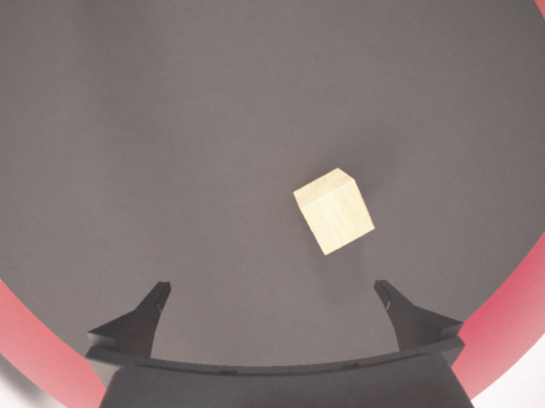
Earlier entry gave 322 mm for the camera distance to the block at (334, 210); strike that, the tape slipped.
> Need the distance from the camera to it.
176 mm
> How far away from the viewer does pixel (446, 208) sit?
226 mm
